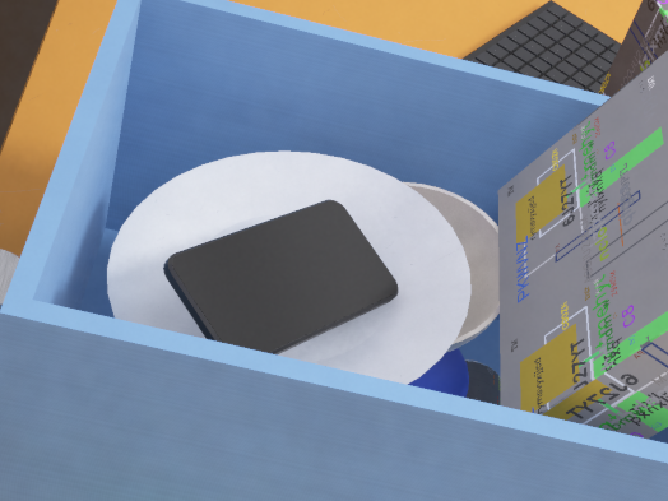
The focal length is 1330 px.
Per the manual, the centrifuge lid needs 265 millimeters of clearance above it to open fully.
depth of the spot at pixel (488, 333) approximately 1012 millimeters
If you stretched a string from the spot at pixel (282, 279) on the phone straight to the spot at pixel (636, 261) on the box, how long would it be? approximately 196 millimeters
